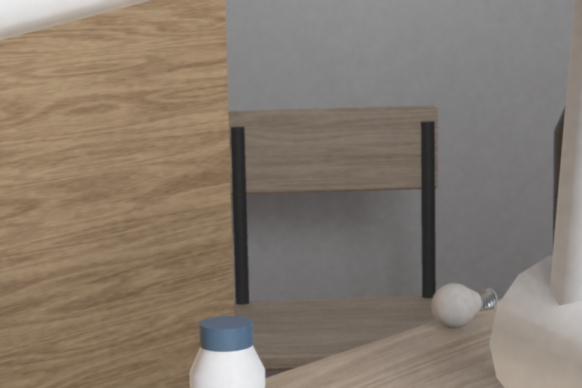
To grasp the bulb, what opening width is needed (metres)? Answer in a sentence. Width-wise, the bulb comes in at 0.03 m.
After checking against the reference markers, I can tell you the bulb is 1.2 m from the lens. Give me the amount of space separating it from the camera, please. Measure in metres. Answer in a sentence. The camera sees the bulb at a depth of 1.2 m.
